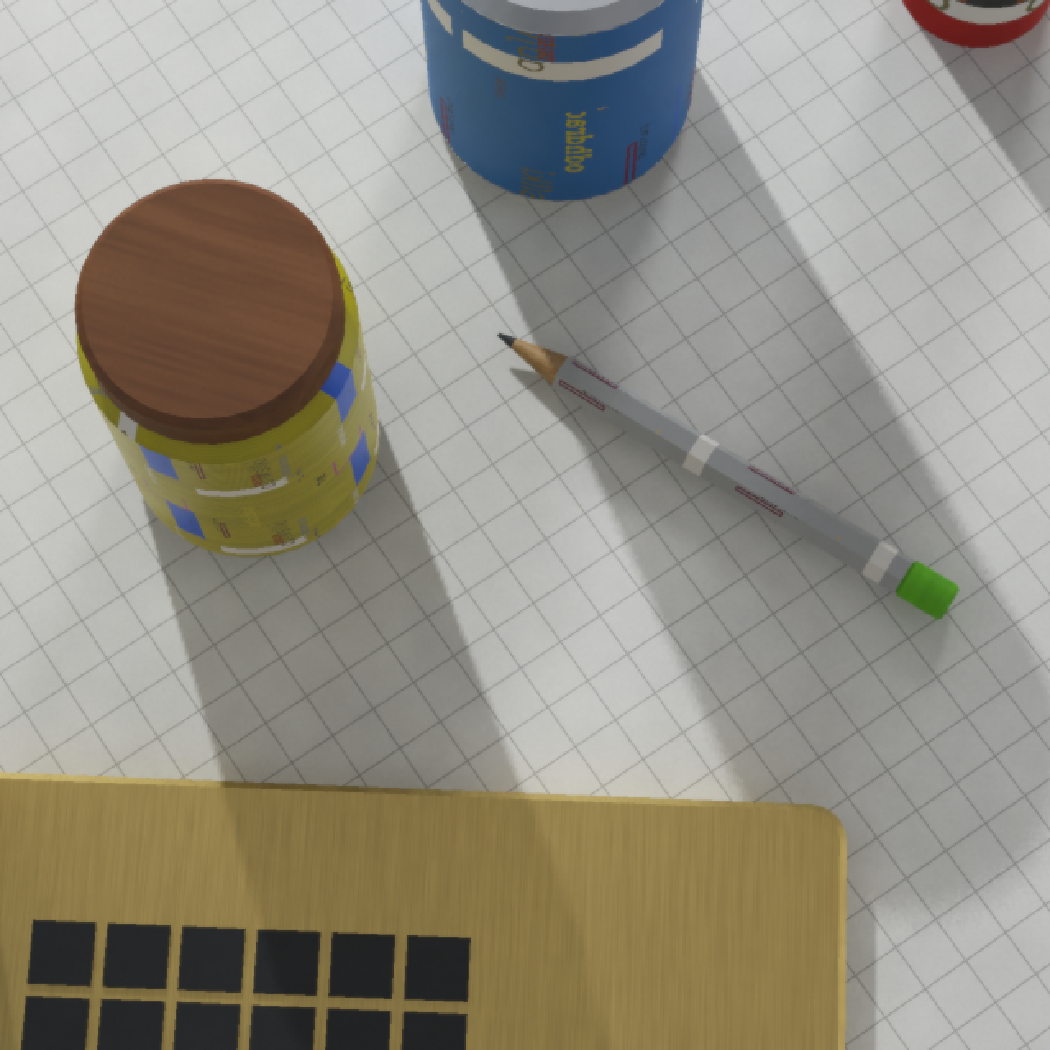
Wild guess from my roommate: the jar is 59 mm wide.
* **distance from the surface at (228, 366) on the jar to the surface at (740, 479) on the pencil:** 159 mm
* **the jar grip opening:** 66 mm
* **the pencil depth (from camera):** 706 mm
